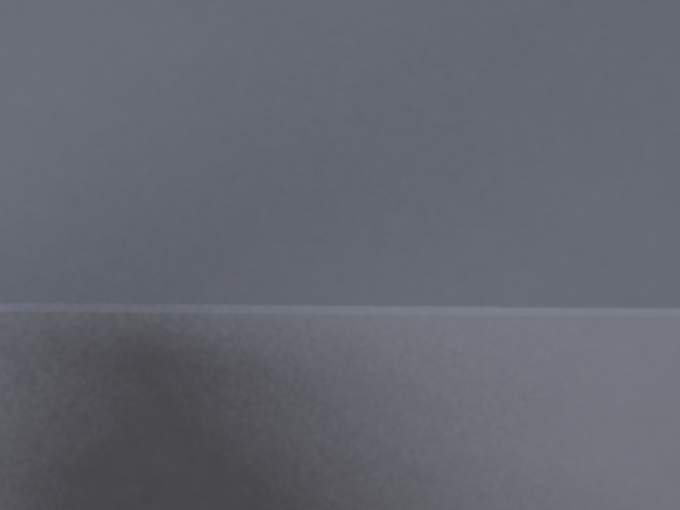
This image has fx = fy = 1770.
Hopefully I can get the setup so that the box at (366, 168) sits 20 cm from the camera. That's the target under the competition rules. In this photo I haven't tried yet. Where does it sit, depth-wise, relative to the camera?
24.3 cm
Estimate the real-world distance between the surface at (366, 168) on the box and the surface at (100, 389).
4.9 cm
